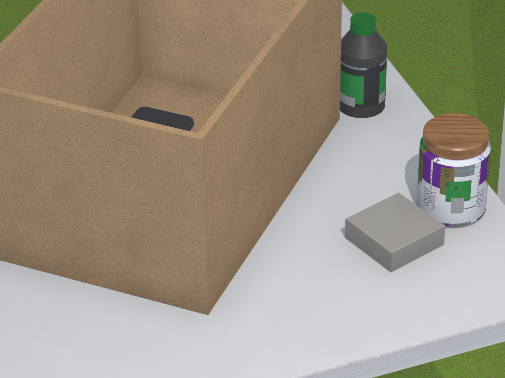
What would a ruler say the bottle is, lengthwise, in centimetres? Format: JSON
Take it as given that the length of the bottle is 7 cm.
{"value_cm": 7}
